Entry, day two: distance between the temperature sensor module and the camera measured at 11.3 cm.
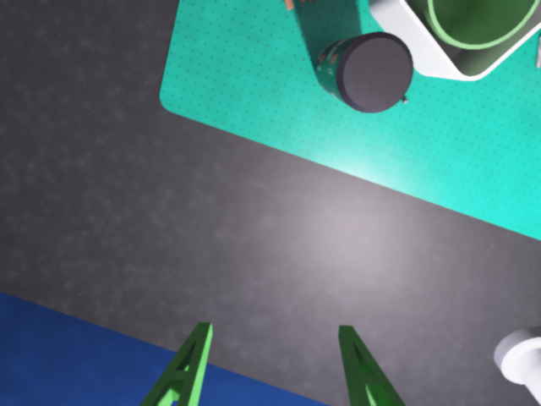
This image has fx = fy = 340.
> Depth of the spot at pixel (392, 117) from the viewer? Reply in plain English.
I'd estimate 37.6 cm.
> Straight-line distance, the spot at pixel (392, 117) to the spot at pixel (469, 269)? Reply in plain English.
The distance is about 23.5 cm.
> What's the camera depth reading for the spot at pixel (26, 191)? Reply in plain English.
It's about 41.5 cm away.
